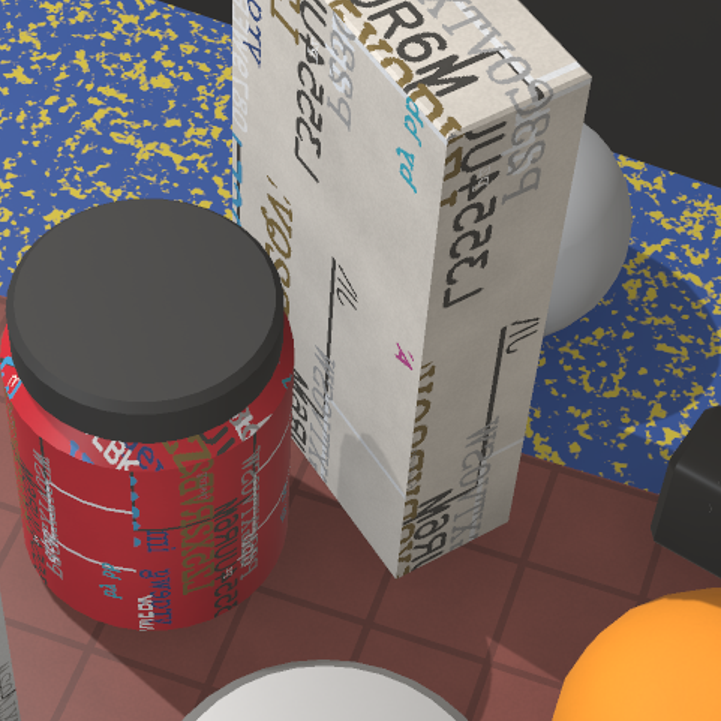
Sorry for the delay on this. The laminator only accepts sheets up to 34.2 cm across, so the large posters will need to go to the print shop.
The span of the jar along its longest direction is 11.1 cm.
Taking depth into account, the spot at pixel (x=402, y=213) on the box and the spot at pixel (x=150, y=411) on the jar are 7.1 cm apart.
